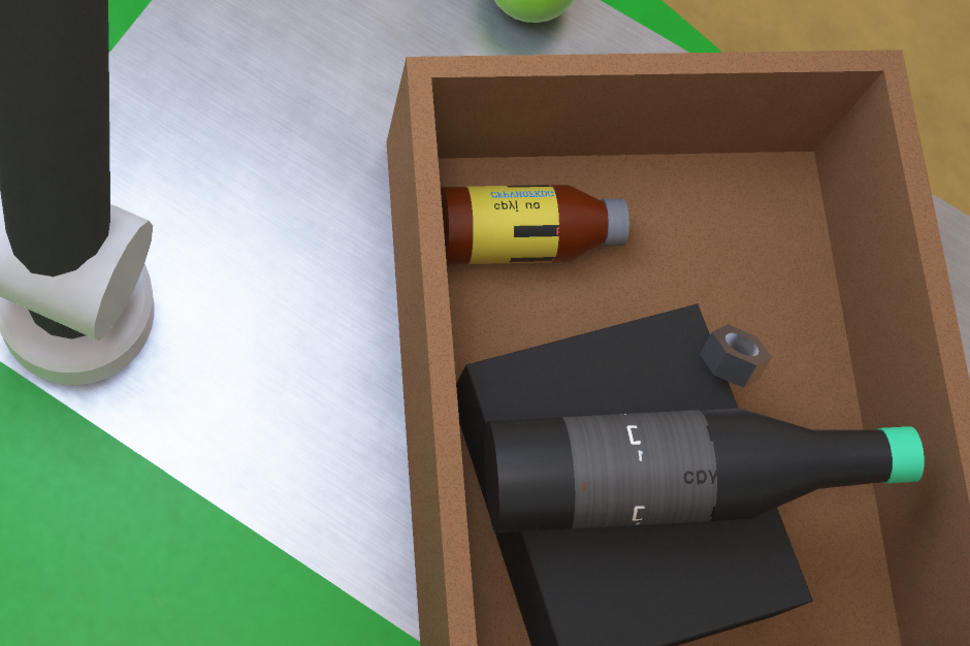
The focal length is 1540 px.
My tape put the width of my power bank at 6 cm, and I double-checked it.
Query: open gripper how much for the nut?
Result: The physical width of the nut comes out to 3.5 cm.
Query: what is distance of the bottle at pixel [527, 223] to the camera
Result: Along the camera's viewing axis, the bottle at pixel [527, 223] is 94.4 cm out.
